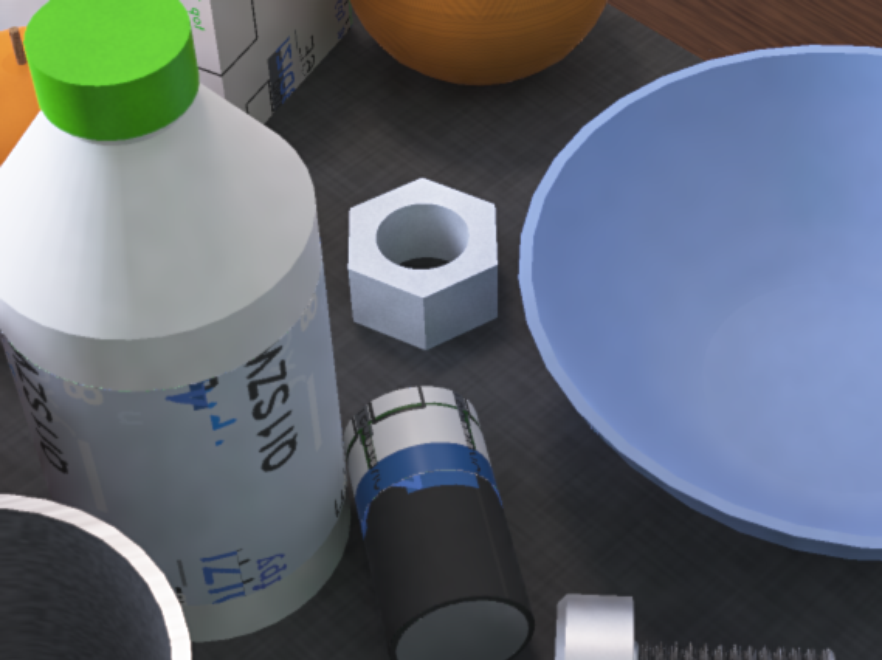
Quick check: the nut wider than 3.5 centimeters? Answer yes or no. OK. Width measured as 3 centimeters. No.
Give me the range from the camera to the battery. That's 31.8 centimeters.
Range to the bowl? 38.6 centimeters.
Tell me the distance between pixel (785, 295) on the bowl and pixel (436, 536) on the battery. I get 10.8 centimeters.
